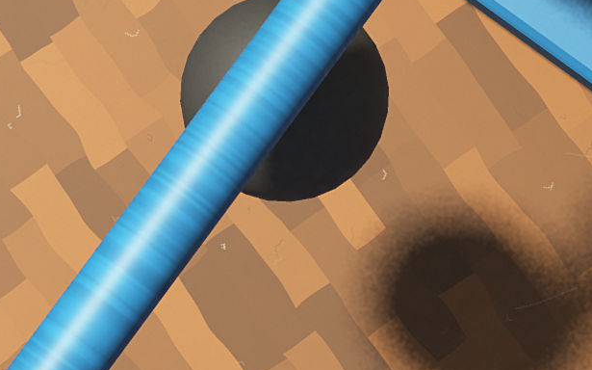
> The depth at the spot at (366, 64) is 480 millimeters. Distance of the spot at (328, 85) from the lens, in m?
It's 0.475 meters away.
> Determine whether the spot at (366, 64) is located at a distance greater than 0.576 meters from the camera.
No
